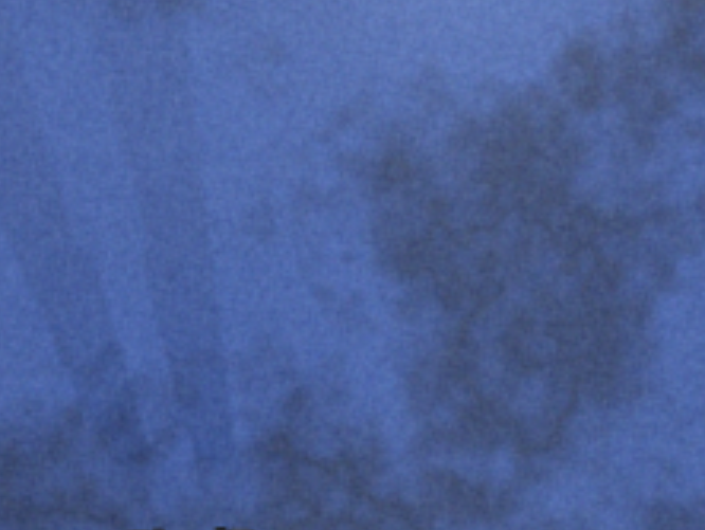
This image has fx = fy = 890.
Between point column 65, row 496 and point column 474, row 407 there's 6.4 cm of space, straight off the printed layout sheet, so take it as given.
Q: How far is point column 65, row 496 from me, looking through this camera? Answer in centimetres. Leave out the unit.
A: 13.1
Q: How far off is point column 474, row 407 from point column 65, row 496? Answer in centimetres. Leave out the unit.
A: 6.4
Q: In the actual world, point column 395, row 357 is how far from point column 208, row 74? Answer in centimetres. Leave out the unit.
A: 5.1
